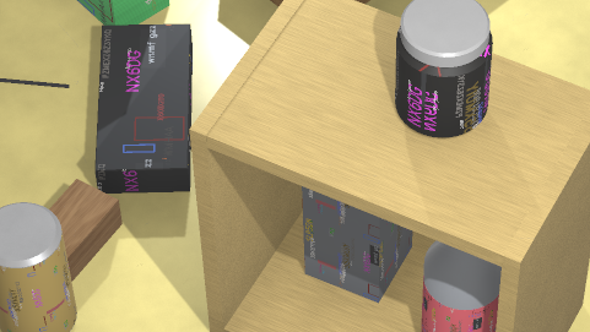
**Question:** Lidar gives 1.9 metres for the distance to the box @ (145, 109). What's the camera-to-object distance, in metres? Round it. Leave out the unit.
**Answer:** 1.9

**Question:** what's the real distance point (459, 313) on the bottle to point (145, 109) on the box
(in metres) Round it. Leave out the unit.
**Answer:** 0.4

